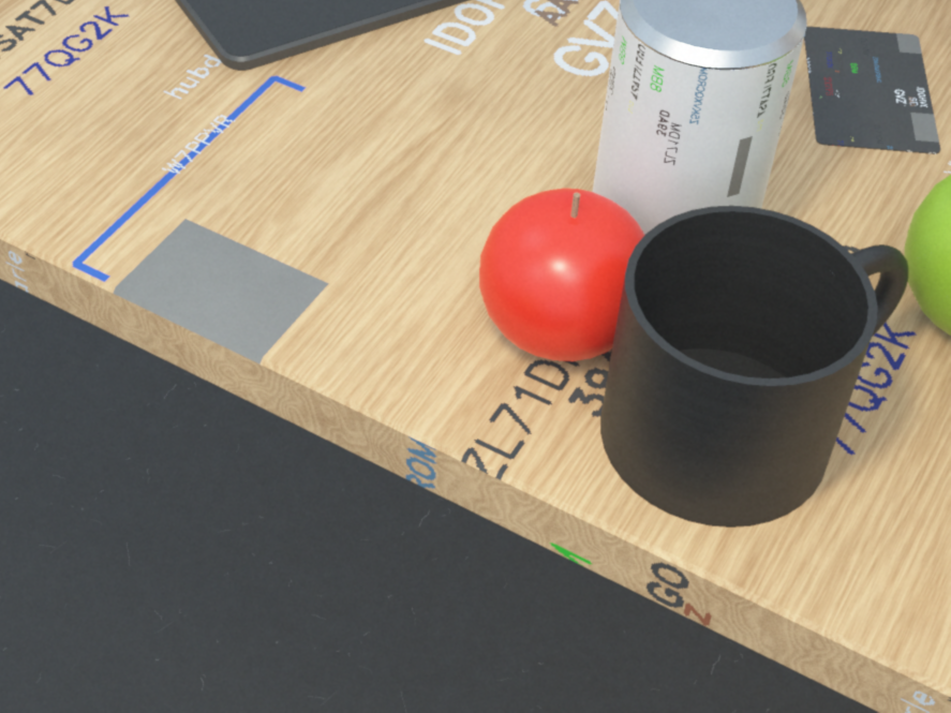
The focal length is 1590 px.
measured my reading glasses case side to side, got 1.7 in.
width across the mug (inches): 3.1
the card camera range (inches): 28.4
